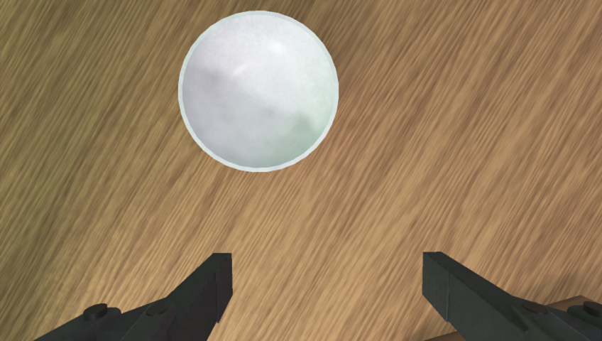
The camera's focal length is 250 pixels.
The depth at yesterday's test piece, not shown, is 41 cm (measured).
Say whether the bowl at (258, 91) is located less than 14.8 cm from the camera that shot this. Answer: Nope.
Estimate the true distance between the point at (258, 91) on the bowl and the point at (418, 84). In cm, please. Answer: Estimated: 13.6 cm.
